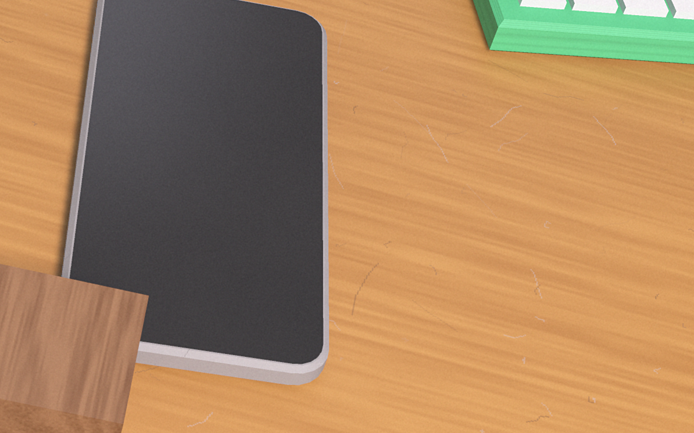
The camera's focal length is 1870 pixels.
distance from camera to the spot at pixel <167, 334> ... 0.498 meters
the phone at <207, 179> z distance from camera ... 0.542 meters
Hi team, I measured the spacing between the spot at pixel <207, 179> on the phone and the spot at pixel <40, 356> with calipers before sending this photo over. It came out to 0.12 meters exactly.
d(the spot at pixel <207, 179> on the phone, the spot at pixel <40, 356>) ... 0.12 meters
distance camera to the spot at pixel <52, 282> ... 0.475 meters
